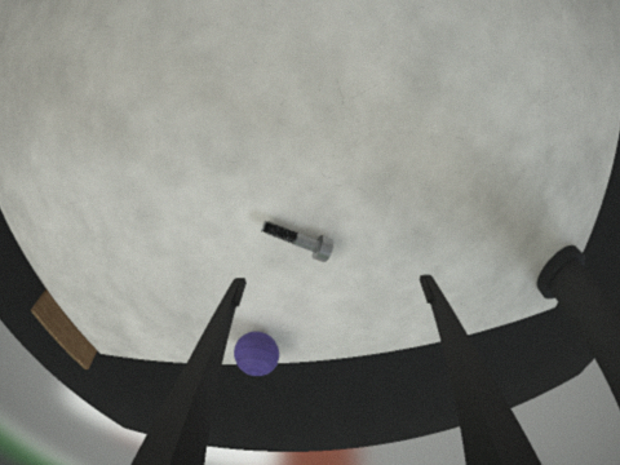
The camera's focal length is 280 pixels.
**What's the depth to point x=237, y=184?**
Around 0.225 meters

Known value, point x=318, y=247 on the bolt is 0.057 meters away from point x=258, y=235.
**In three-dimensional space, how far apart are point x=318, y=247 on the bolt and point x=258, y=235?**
0.057 meters

